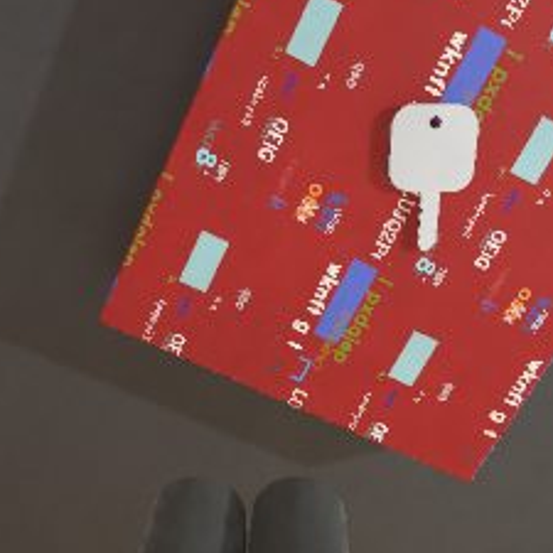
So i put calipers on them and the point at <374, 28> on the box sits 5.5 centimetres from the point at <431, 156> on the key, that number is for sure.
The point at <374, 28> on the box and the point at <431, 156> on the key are 5.5 centimetres apart.
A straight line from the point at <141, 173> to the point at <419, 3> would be 15 centimetres long.
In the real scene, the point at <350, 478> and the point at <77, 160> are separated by 22.7 centimetres, point to point.
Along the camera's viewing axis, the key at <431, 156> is 28.4 centimetres out.
